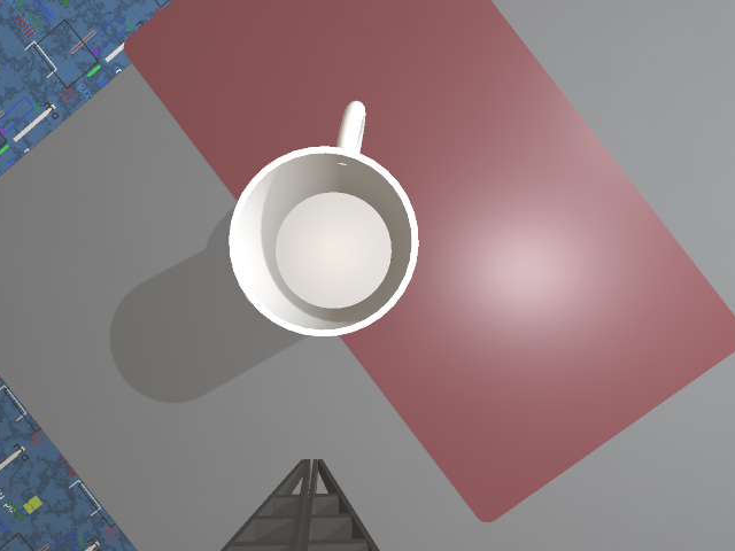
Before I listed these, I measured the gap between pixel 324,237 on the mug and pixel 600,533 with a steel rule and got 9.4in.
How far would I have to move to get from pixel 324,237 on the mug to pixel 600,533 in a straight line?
9.4in
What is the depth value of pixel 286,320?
5.9in
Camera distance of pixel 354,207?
8.9in
